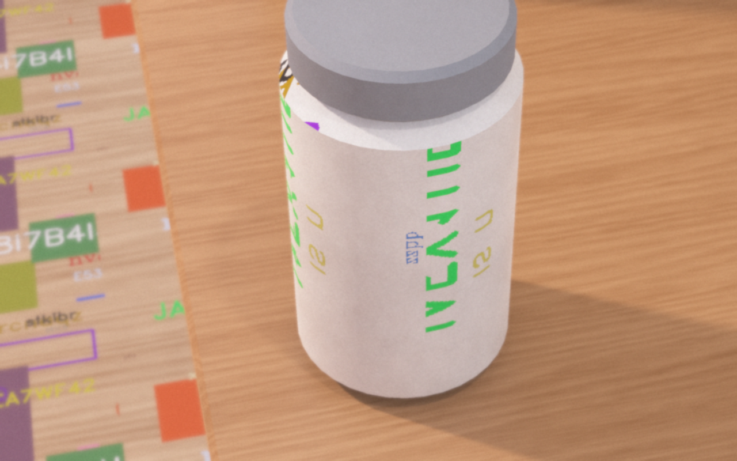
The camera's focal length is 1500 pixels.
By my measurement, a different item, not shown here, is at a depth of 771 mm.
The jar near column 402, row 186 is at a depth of 361 mm.
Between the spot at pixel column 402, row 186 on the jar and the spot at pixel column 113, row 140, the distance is 1472 mm.
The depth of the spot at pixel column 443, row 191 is 365 mm.
